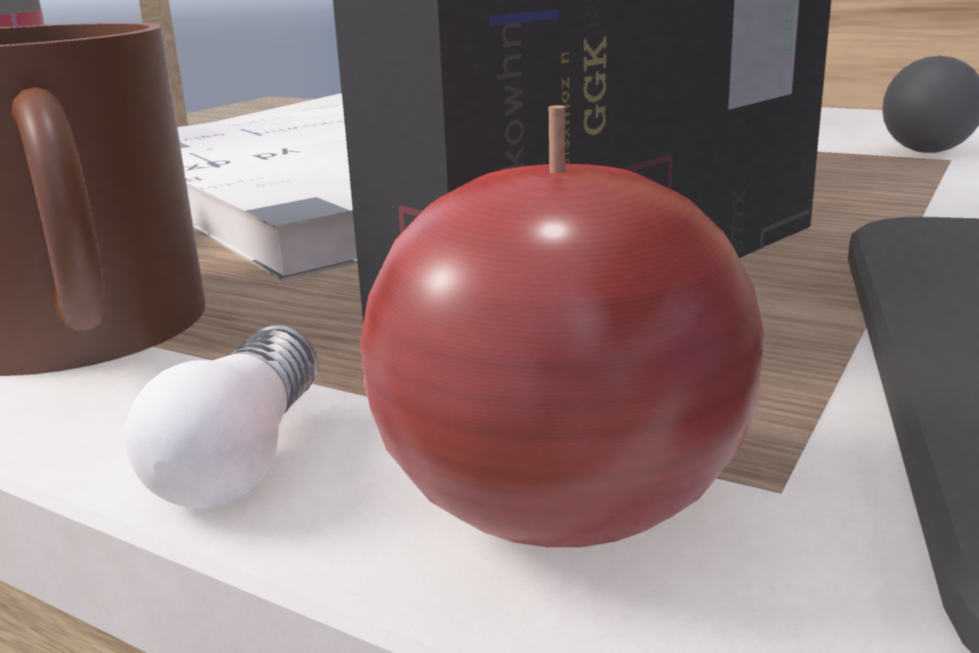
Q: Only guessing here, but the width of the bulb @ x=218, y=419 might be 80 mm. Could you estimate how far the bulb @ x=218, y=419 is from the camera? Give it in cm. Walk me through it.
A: Real size ~ 2.4 cm
Edges: (202, 360), (256, 484)
Size in pixels = sqrt((256 - 202)**2 + (484 - 360)**2) = 135 px
Focal length ~ 950 px
Distance = focal length * real size / size in pixels = 950 * 2.4 / 135 = 16.9 cm
